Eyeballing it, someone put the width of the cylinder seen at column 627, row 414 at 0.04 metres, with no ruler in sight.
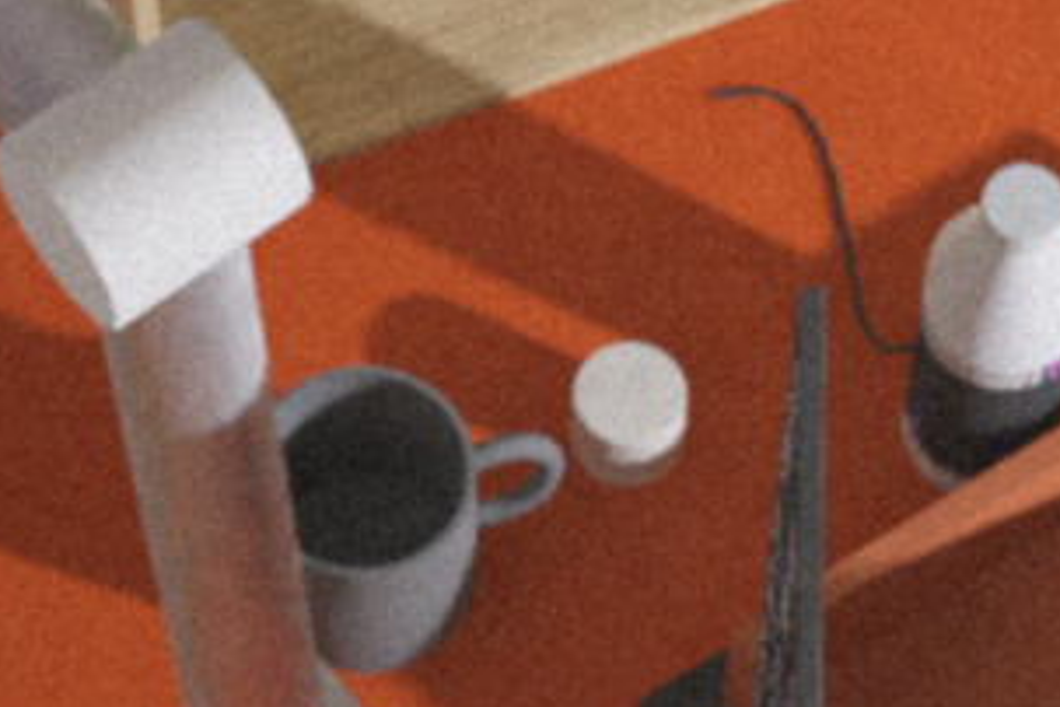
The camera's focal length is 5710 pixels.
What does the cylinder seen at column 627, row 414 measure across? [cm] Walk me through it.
Depth ≈ 221.7 cm
Endpoints: (575, 414), (683, 414)
Span in pixels = 683 - 575 = 108 px
Physical span = depth × span in pixels / focal length = 221.7 × 108 / 5710 = 4.2 cm
